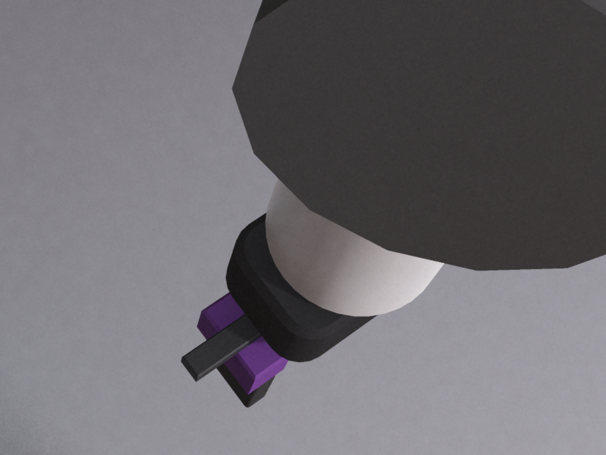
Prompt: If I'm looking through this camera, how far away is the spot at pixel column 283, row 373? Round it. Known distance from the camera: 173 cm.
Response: 173 cm.

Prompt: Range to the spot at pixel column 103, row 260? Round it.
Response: 182 cm.

